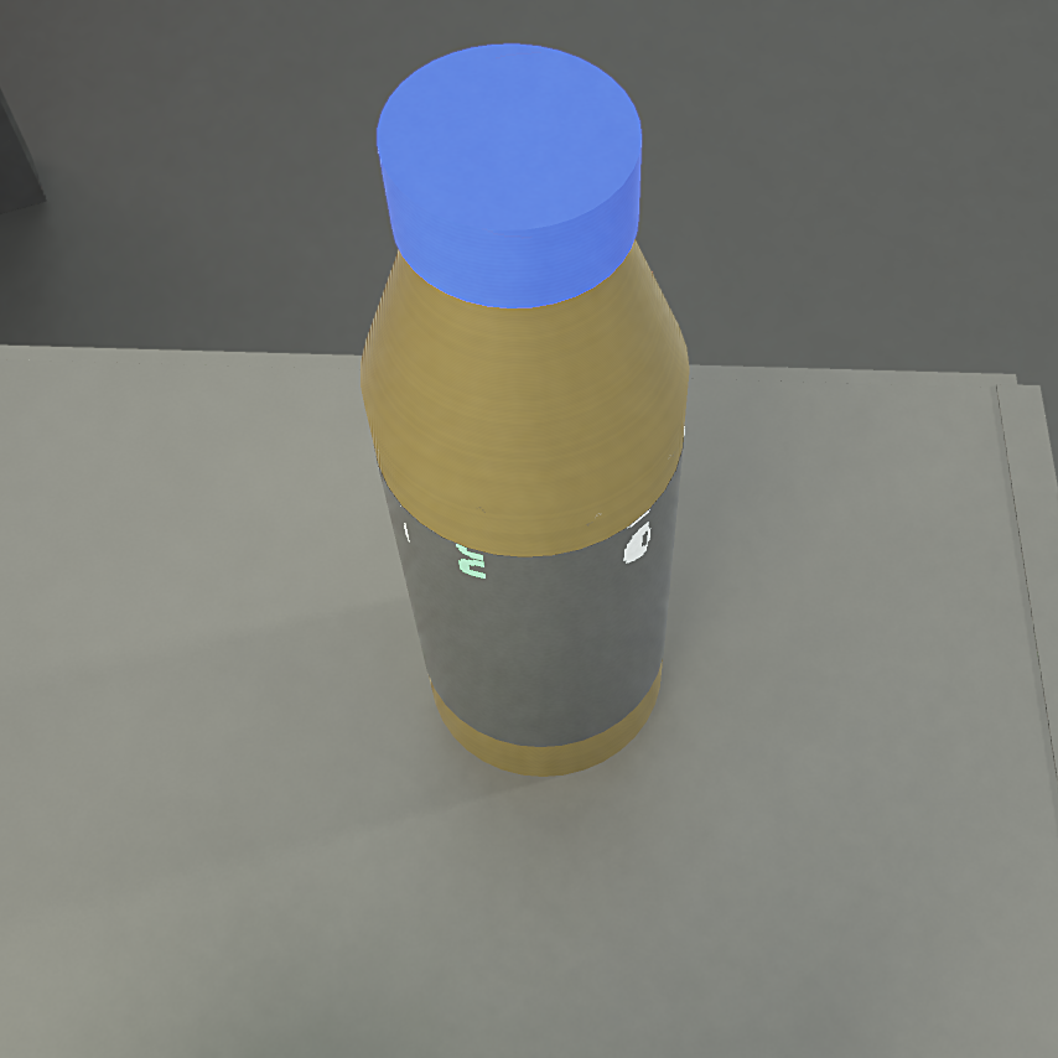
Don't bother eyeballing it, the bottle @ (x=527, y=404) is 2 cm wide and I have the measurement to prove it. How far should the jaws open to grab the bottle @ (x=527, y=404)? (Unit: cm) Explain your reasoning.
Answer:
Real size = 2.0 cm (your figure)
So the width is 2.0 cm.
